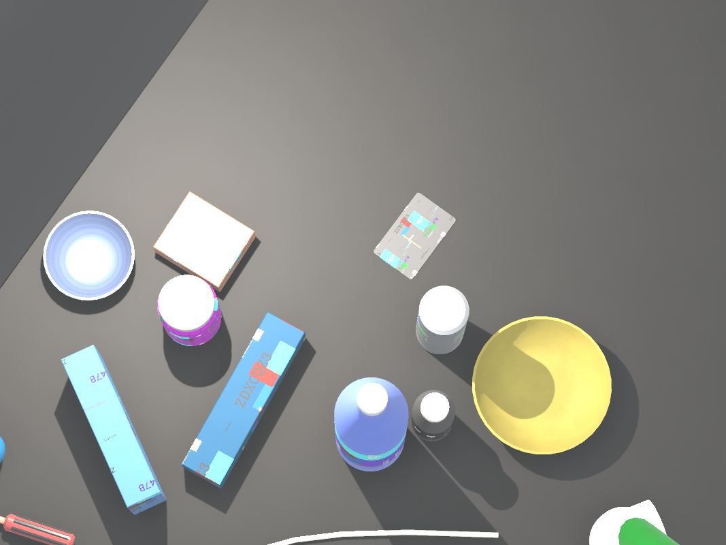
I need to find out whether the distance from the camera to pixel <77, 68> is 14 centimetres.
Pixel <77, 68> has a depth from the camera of 288 centimetres.
